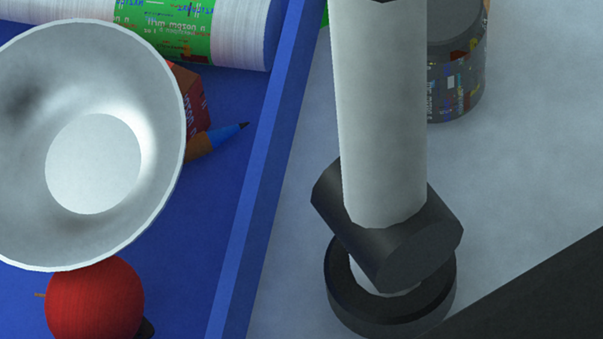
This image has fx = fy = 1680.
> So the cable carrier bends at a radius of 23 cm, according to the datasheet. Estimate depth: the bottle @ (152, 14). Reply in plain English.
I'd say 124 cm.
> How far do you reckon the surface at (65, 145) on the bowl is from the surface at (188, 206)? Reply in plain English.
roughly 10.4 cm
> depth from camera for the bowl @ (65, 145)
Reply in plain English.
That's 117.5 cm.
